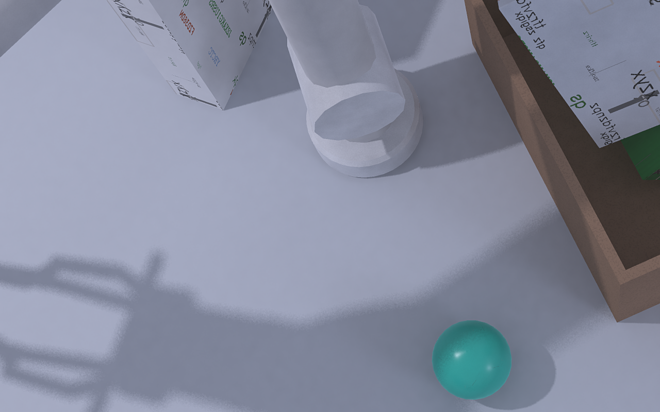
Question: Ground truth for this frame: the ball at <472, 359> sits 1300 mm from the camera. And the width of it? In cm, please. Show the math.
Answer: Distance = 130.0 cm (as stated)
Edges: (432, 359), (511, 359)
Span in pixels = 511 - 432 = 79 px
Focal length: about 1240 px
Physical span = distance * span in pixels / focal length = 130.0 * 79 / 1240 = 8.3 cm
